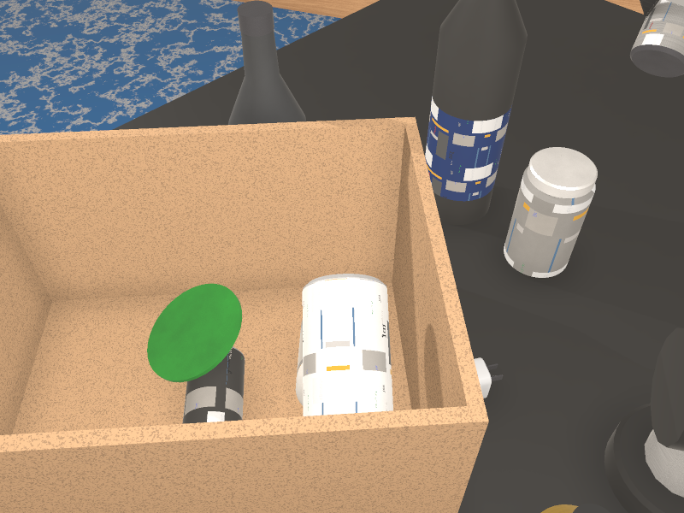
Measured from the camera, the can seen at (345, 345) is 0.453 meters away.
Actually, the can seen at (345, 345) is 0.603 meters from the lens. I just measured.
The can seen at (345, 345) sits 0.603 meters from the camera.
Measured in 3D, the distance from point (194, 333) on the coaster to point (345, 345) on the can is 0.288 meters.
